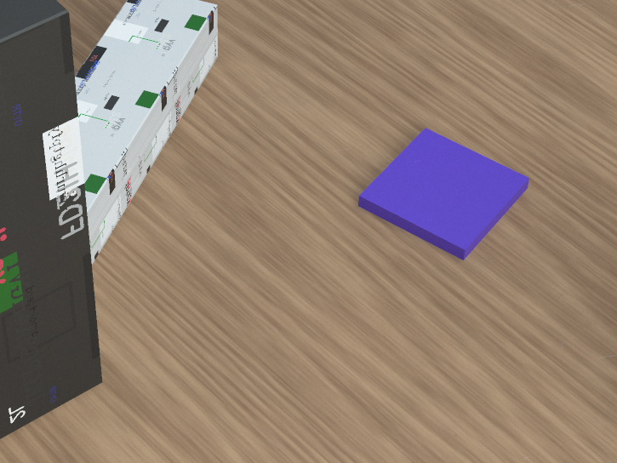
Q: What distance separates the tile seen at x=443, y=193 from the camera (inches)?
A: 32.8
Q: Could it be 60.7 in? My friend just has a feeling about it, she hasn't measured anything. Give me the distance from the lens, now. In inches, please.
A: 32.8
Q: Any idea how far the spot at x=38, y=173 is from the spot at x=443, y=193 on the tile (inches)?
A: 10
